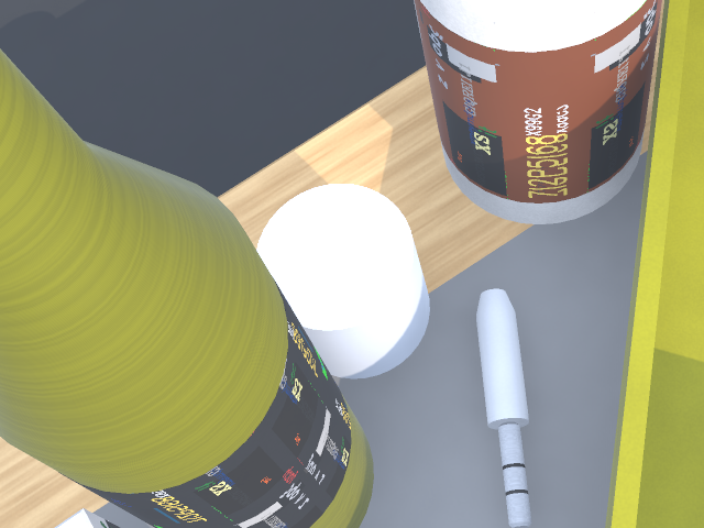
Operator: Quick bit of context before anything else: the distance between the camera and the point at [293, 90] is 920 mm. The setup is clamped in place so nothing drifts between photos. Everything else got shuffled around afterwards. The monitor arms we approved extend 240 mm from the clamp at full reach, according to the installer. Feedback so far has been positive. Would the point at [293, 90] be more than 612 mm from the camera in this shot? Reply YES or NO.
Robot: YES
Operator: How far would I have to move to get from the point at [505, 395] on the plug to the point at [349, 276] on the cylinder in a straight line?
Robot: 58 mm
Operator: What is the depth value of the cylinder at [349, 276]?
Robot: That's 306 mm.
